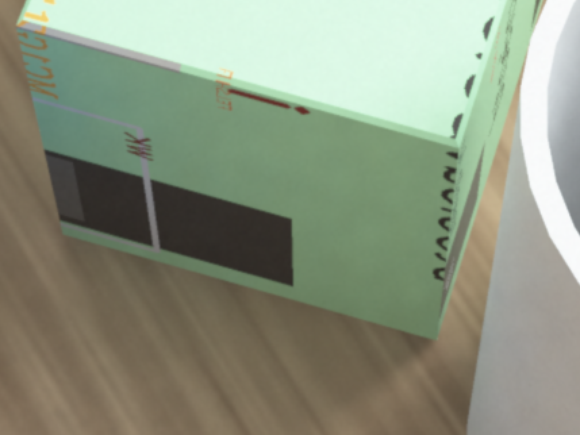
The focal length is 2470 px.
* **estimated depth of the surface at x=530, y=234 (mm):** 292
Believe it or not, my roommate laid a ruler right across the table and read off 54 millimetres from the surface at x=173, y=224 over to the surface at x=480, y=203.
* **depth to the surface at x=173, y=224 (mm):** 390
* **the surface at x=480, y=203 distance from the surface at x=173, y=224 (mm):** 54
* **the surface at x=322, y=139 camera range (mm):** 346
